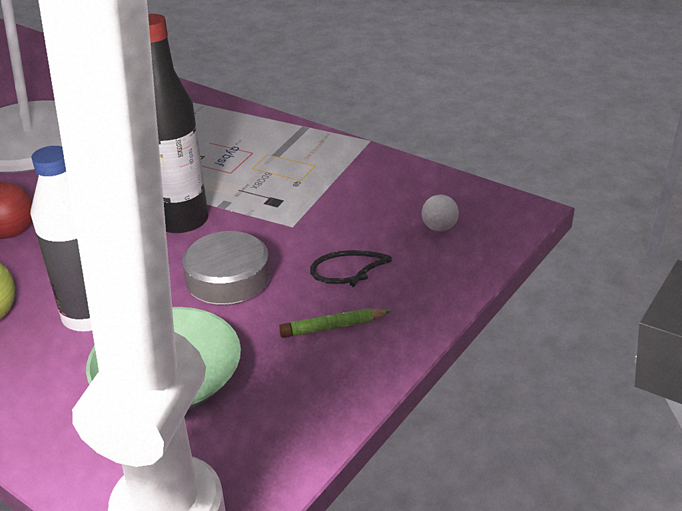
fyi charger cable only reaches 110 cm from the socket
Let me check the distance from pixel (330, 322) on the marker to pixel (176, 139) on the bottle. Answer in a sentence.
The segment joining pixel (330, 322) on the marker and pixel (176, 139) on the bottle has a length of 25.1 cm.
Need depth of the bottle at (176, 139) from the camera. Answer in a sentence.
The range from the camera to the bottle at (176, 139) is 87.1 cm.
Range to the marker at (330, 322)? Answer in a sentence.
The camera sees the marker at (330, 322) at a depth of 79.8 cm.
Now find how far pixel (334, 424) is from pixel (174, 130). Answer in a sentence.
A straight line from pixel (174, 130) to pixel (334, 424) would be 34.9 cm long.
